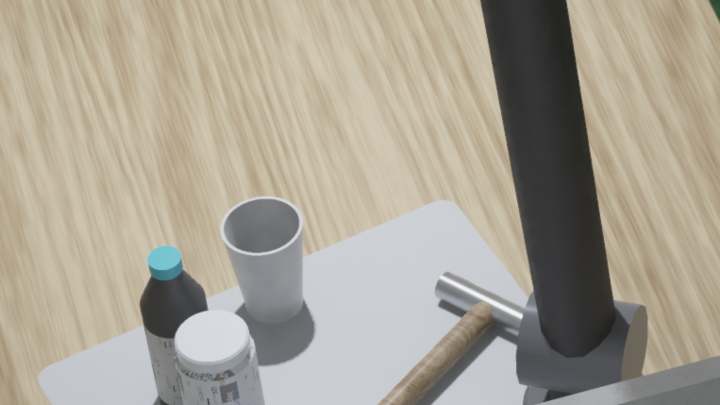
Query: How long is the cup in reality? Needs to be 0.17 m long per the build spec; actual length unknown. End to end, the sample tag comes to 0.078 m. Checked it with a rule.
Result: 0.12 m
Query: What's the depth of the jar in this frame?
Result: 3.37 m
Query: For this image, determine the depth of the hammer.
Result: 3.48 m
